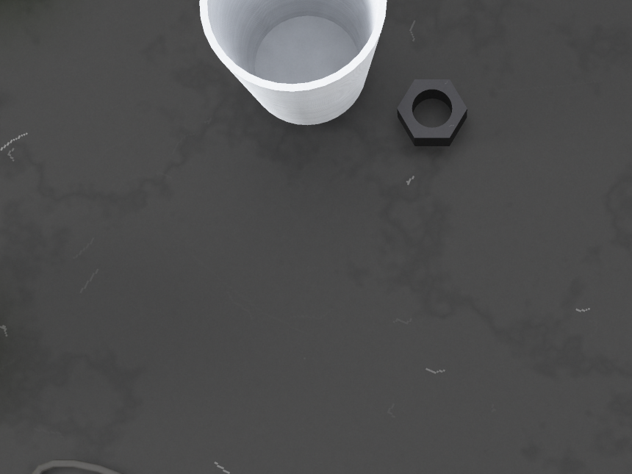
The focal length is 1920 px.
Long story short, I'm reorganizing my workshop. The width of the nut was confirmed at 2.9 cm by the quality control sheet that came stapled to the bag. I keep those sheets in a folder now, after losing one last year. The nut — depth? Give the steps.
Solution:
Physical size ≈ 2.9 cm (your figure)
Endpoints: (397, 112), (467, 112)
Size in pixels = 467 - 397 = 70 px
Distance from the camera = focal length × physical size / size in pixels = 1920 × 2.9 / 70 = 79.5 cm
